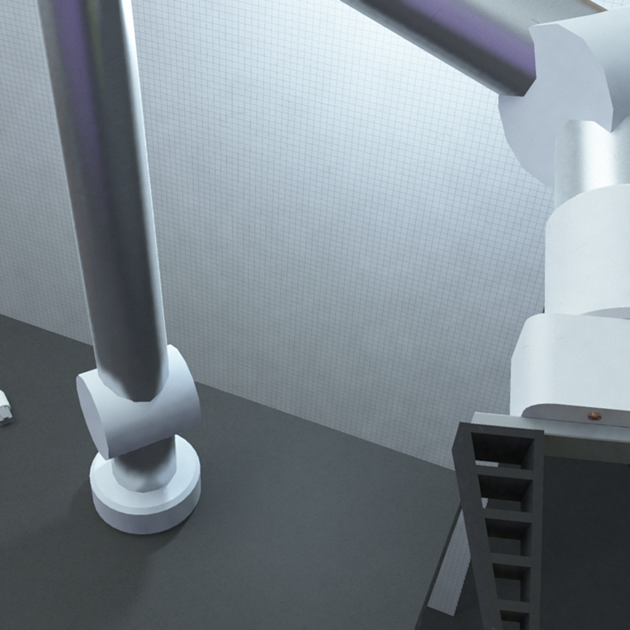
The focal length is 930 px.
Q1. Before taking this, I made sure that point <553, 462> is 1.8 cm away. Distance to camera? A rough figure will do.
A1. I think there's been a mix-up: it looks like 186 cm, not 1.8 cm.

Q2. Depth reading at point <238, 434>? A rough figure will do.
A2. 87 cm

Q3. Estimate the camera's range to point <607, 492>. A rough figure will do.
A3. 181 cm

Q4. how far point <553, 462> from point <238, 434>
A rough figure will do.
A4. 114 cm

